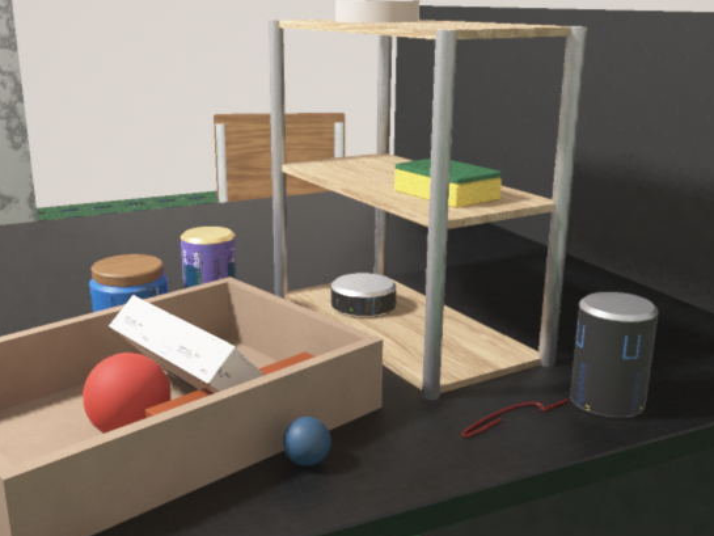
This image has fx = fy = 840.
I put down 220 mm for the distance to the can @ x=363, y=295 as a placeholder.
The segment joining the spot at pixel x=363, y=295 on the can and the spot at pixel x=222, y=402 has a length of 378 mm.
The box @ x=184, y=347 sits 774 mm from the camera.
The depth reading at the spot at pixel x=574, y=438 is 799 mm.
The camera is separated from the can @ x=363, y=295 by 1052 mm.
